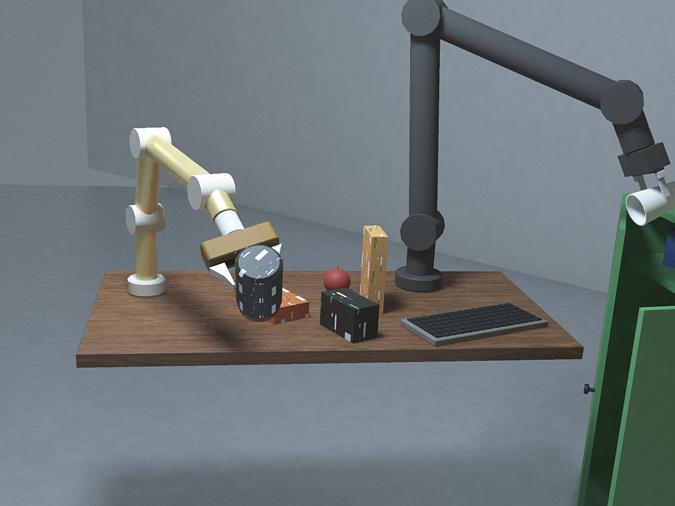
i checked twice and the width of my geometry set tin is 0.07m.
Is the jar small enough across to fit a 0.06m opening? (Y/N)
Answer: N.
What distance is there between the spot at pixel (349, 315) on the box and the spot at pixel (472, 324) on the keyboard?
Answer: About 0.28m.
